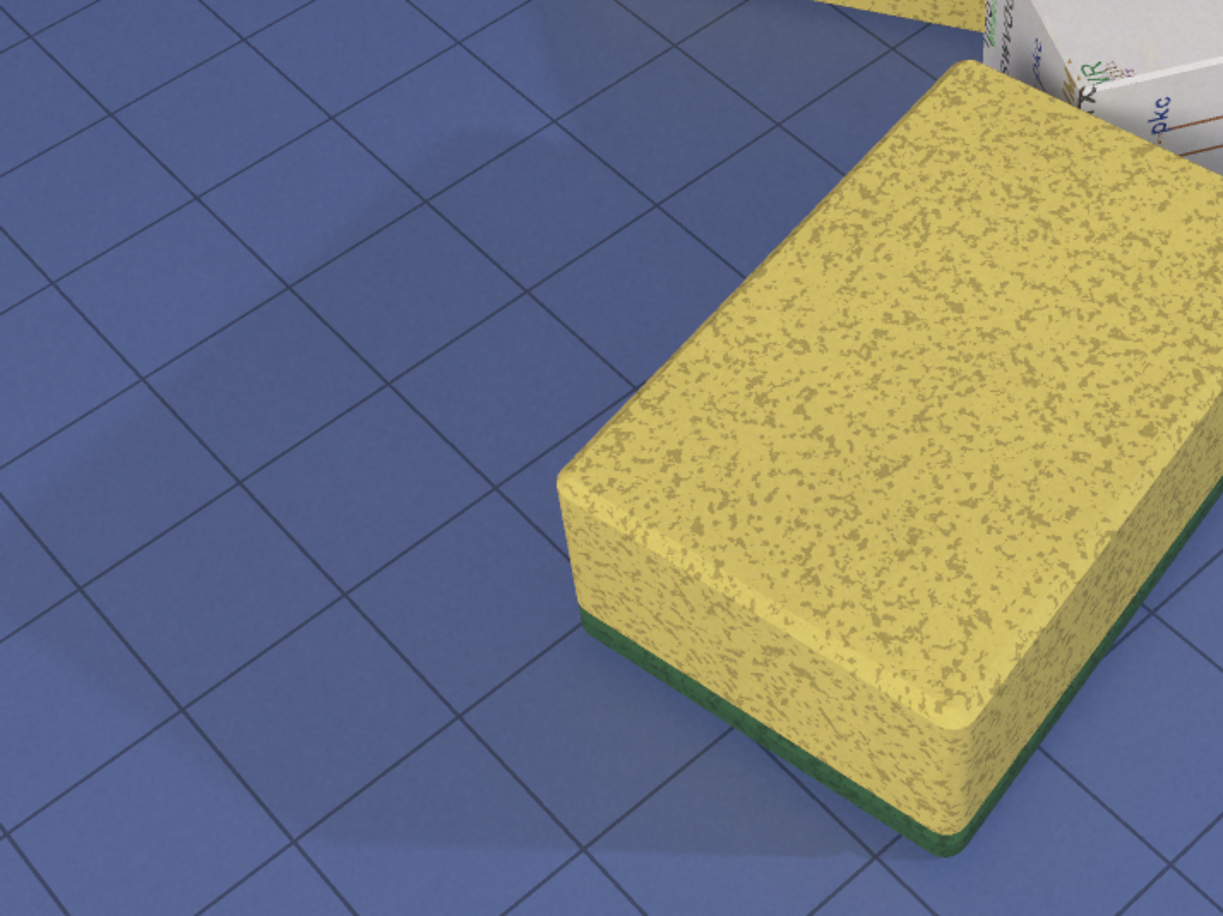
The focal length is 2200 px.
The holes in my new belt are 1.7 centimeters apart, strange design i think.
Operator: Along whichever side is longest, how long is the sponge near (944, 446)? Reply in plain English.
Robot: 11.1 centimeters, roughly.
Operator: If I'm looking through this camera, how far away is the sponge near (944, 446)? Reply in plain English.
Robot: 31 centimeters or so.
